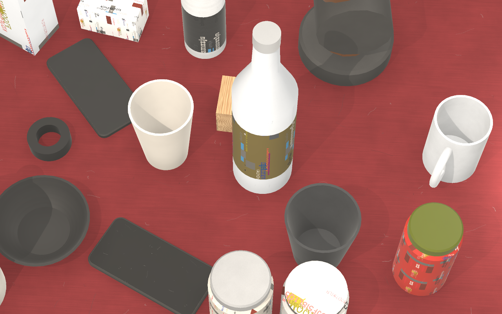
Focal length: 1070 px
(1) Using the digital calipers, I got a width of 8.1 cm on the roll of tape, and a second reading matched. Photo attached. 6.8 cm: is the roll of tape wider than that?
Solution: Yes
